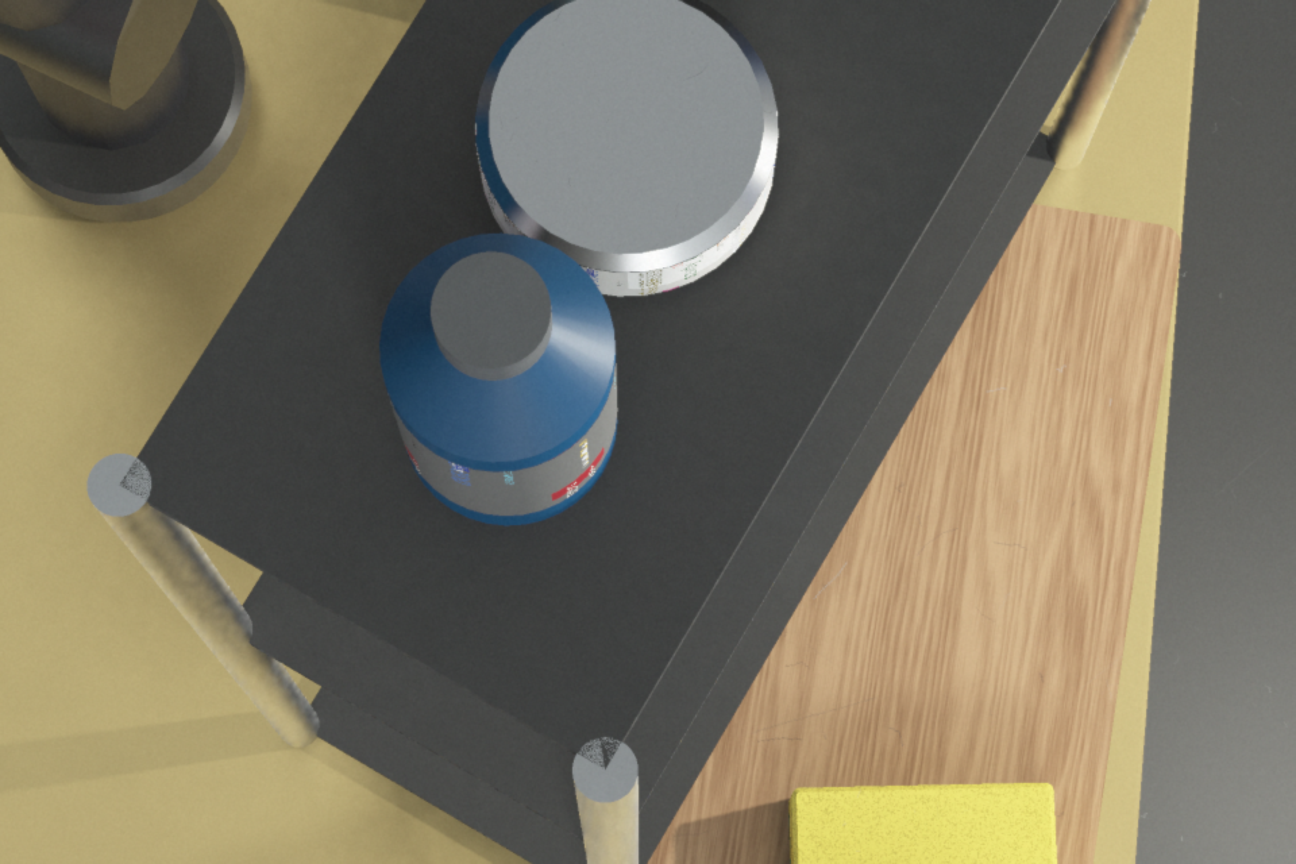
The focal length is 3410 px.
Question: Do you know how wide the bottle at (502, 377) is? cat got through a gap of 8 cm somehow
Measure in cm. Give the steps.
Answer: Depth ≈ 88.1 cm
Edges: (384, 379), (616, 379)
Size in the image = 616 - 384 = 232 px
Real size = depth * size in the image / focal length = 88.1 * 232 / 3410 = 6.0 cm
